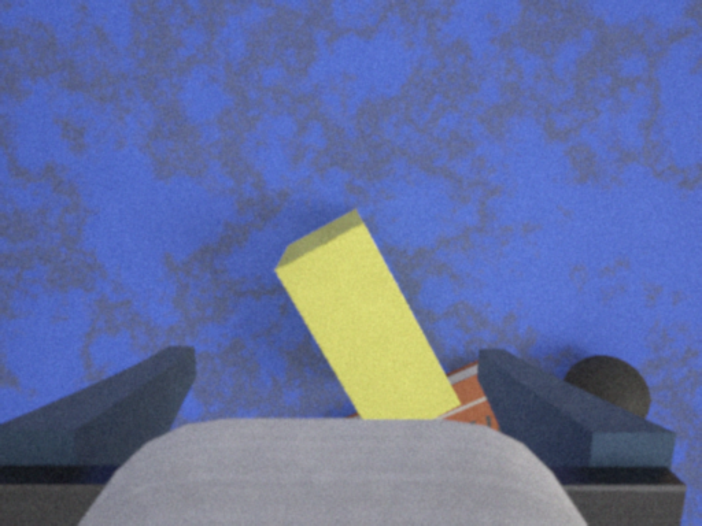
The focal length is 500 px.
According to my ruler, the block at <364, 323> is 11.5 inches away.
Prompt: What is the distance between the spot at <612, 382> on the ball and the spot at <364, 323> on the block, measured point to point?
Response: 7.4 inches.

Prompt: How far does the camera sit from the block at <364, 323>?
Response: 11.5 inches.

